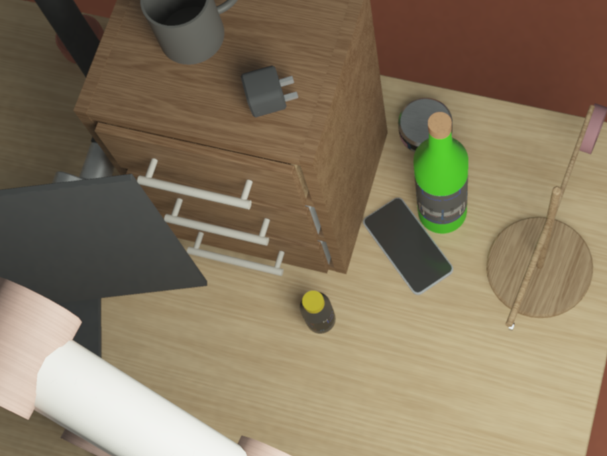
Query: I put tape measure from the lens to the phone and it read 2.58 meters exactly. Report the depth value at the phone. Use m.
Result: 2.58 meters.
